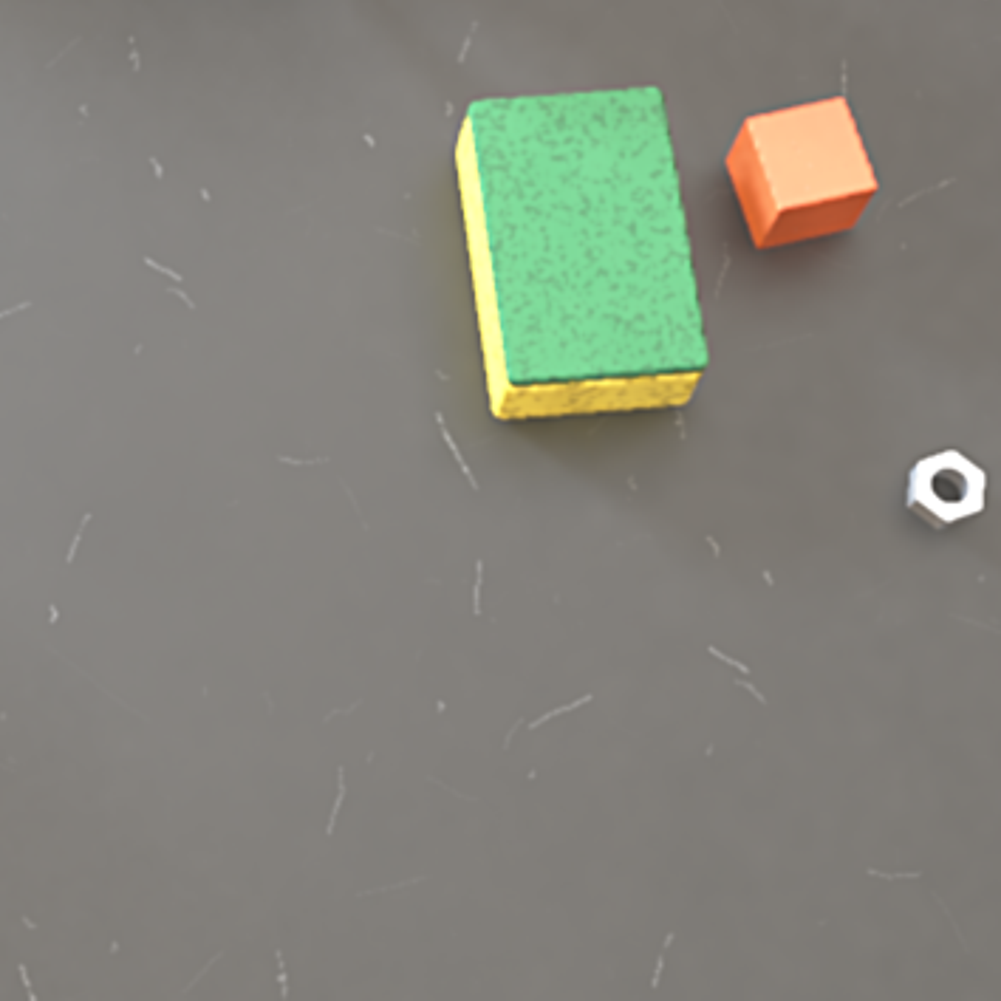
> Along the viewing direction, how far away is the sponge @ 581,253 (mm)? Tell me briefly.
Around 832 mm.
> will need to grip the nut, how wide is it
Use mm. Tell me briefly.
I'd say 21 mm.
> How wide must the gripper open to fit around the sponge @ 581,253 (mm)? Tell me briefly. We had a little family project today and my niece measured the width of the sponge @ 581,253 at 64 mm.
64 mm wide.
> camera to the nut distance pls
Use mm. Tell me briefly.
It's 831 mm away.
